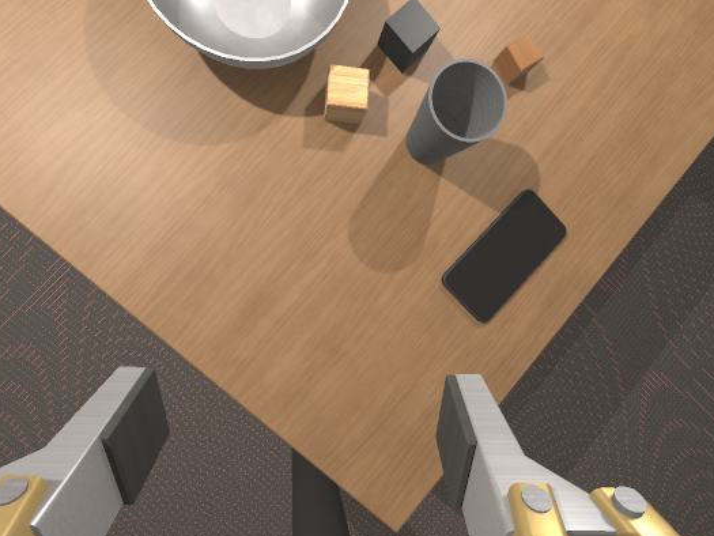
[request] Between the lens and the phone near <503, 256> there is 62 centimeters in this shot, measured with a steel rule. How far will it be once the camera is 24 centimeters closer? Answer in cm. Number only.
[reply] 38
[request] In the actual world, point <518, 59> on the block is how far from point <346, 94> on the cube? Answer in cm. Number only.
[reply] 26
